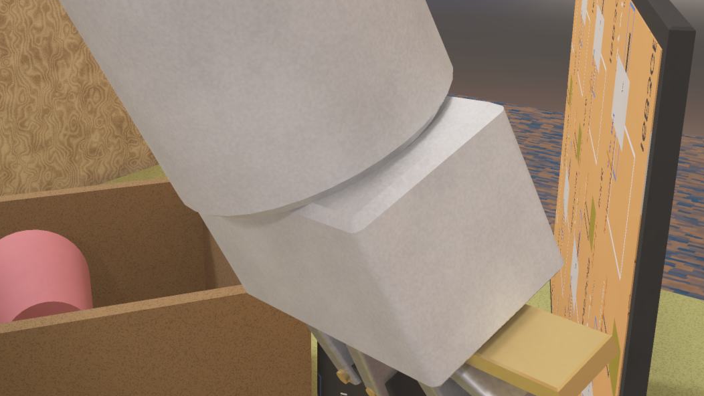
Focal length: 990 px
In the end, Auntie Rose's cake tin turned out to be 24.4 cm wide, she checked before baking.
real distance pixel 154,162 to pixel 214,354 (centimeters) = 84.6
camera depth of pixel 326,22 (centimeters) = 19
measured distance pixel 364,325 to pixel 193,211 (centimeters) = 70.3
